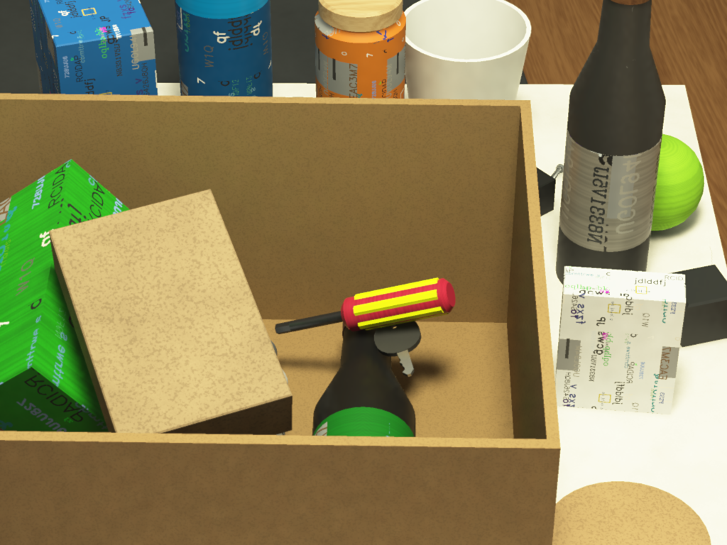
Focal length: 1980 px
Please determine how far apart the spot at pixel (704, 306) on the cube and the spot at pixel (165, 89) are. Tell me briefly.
I'd say 18.5 in.
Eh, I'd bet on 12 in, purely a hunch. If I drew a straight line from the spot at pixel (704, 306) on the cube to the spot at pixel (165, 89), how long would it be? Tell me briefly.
Around 18.5 in, point to point.
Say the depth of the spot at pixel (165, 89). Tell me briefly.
That's 58.7 in.
